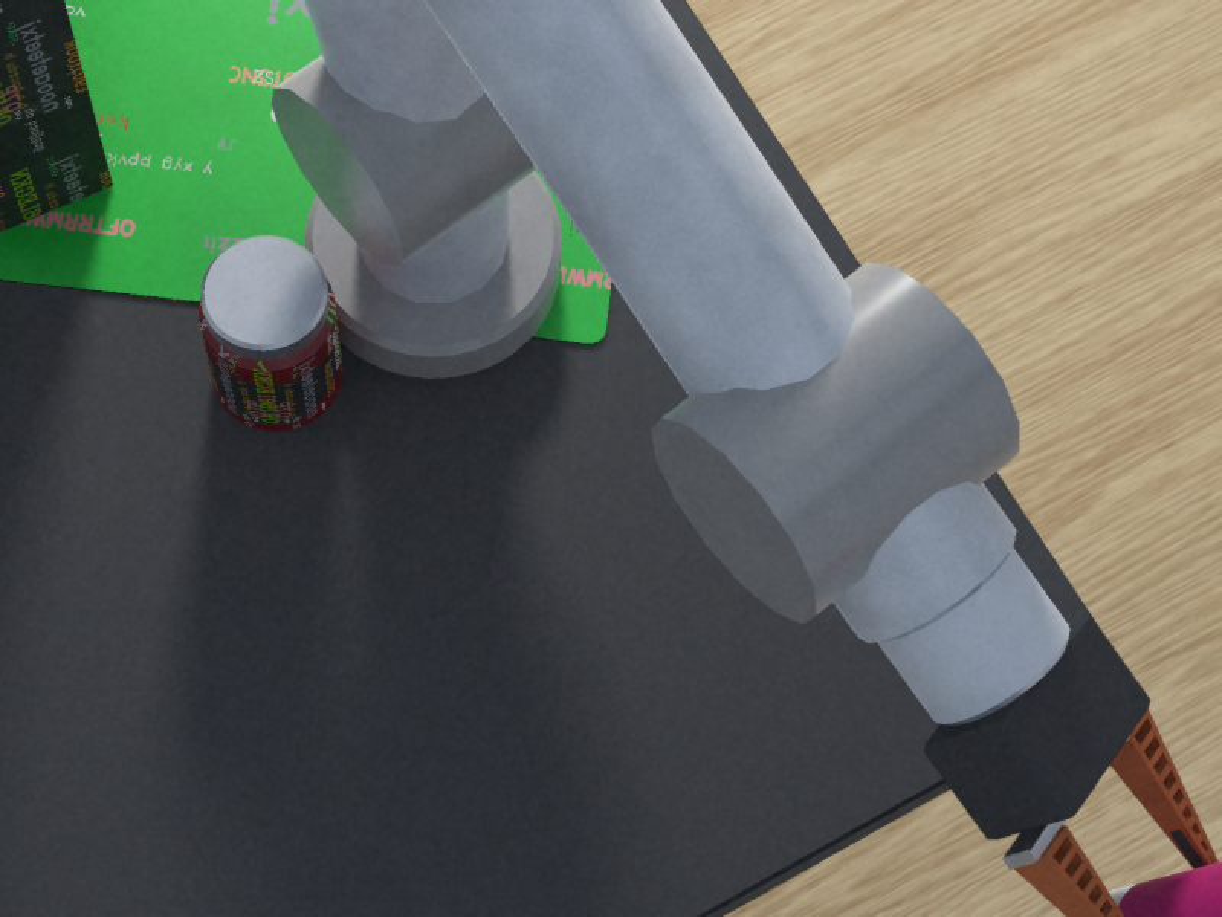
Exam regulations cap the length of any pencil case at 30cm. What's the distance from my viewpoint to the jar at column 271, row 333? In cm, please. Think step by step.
Actual size ~ 6.3 cm
Endpoints: (205, 348), (336, 319)
Size in the image = sqrt((336 - 205)**2 + (348 - 319)**2) = 134 px
Focal length ~ 2810 px
Depth = focal length * actual size / size in the image = 2810 * 6.3 / 134 = 132.1 cm
